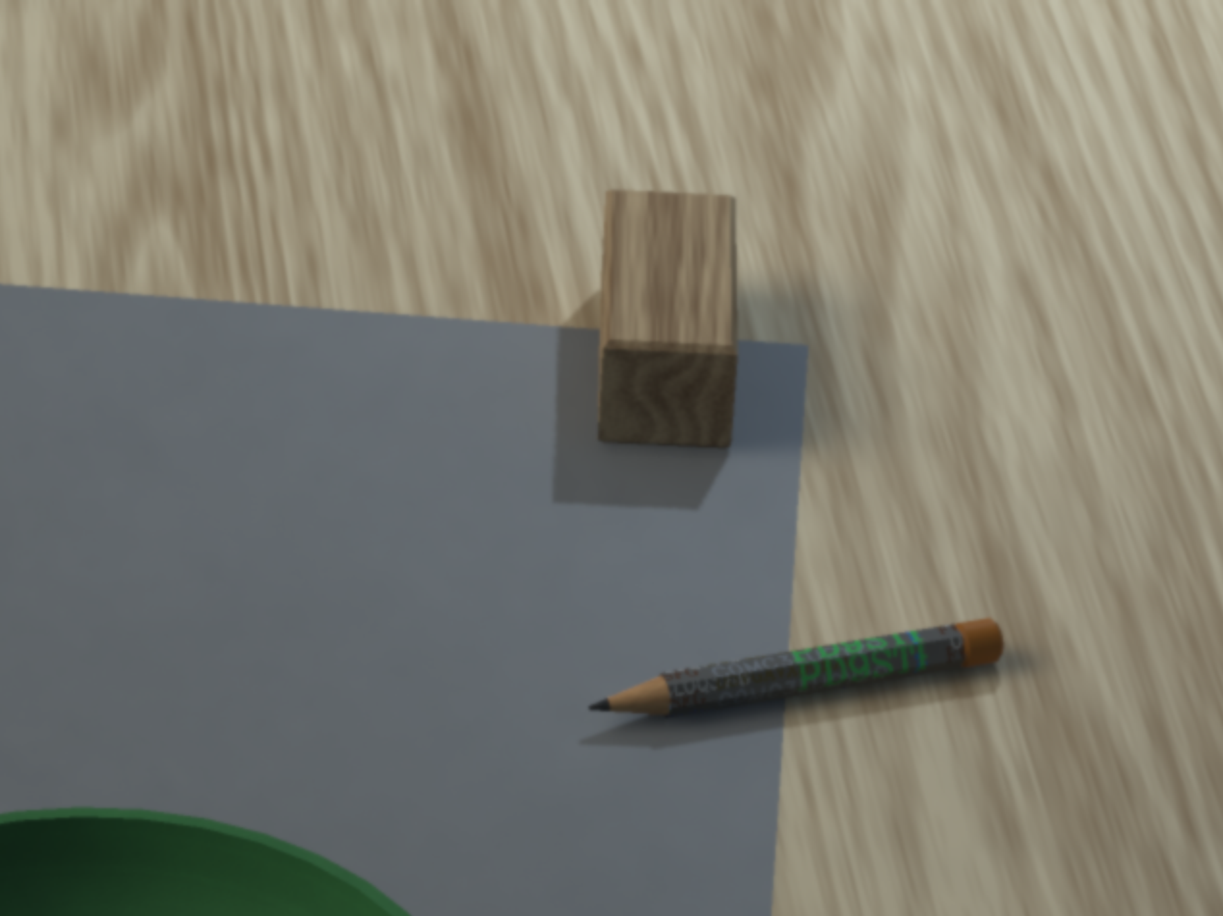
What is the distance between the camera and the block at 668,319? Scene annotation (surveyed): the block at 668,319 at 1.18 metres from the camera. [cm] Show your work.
Depth = 118.0 cm (given)
Answer: 118.0 cm
